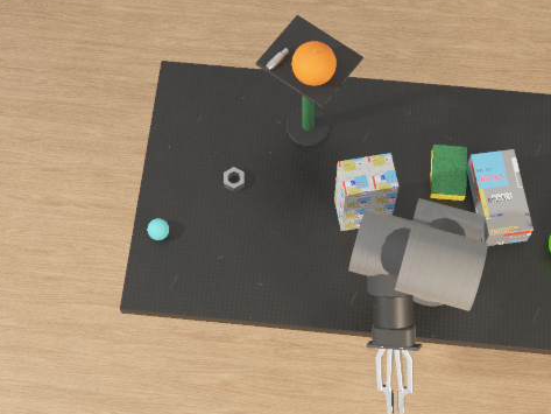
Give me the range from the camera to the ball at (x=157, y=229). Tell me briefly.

Close to 6.4 feet.

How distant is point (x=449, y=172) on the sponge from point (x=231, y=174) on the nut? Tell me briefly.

approx 1.4 feet

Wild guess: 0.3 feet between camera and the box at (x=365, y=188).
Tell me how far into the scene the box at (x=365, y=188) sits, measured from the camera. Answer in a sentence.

The depth is 6 feet.

